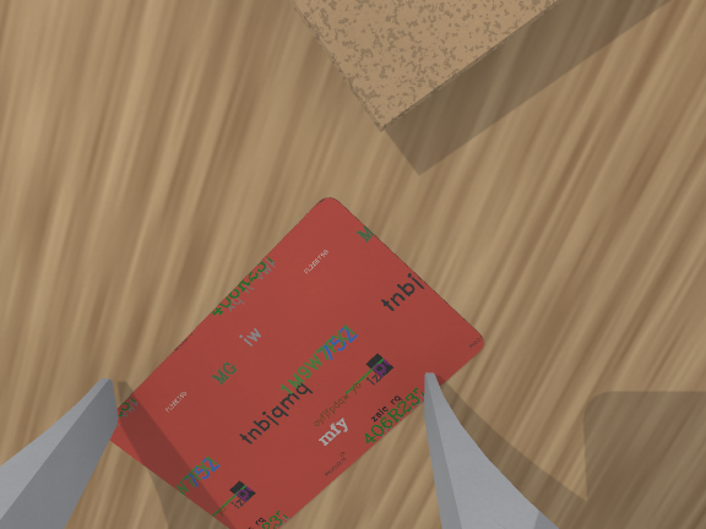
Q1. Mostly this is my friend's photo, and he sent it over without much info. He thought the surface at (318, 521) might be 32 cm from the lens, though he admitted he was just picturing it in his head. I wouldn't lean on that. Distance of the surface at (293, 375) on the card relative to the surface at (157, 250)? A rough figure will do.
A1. Around 4 cm

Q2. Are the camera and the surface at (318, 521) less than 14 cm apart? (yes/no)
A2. No

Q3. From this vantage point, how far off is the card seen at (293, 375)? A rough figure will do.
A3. Around 16 cm

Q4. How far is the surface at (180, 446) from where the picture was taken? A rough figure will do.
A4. Around 17 cm

